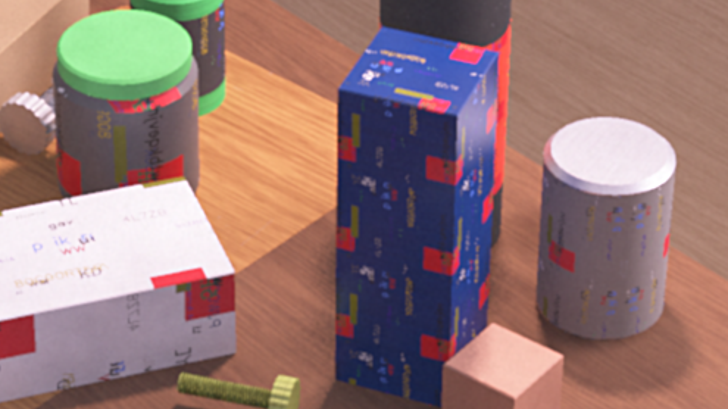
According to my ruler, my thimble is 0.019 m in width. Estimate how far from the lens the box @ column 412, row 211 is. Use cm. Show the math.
Real size ≈ 8.8 cm
Edges: (338, 213), (490, 220)
Apparent size = √((490 - 338)² + (220 - 213)²) = 152 px
Focal length ≈ 2980 px
Depth = focal length · real size / apparent size = 2980 · 8.8 / 152 = 172.5 cm
